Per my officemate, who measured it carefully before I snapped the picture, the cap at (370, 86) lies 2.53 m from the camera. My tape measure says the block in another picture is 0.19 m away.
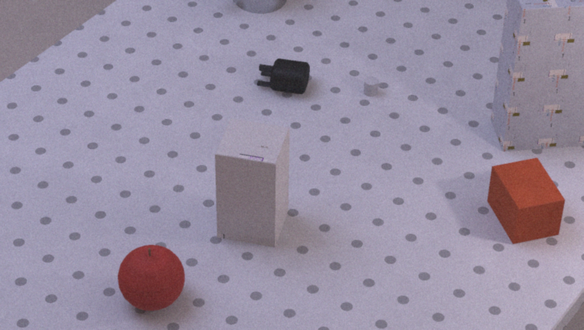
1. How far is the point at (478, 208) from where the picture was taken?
2.33 m
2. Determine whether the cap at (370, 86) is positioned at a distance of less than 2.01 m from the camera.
No
